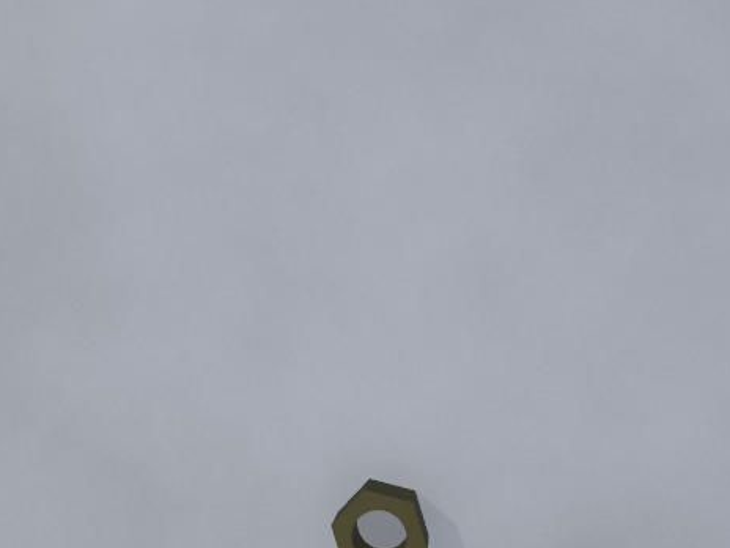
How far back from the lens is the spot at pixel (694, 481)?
About 13.4 centimetres.

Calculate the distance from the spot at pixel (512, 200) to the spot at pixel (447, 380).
About 3.7 centimetres apart.

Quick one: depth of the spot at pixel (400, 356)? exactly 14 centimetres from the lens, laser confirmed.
According to the information above, 14 centimetres.

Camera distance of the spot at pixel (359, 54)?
The camera is 14.2 centimetres from the spot at pixel (359, 54).

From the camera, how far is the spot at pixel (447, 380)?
The camera is 13.9 centimetres from the spot at pixel (447, 380).

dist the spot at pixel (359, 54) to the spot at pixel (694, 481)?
It comes to 10.3 centimetres.

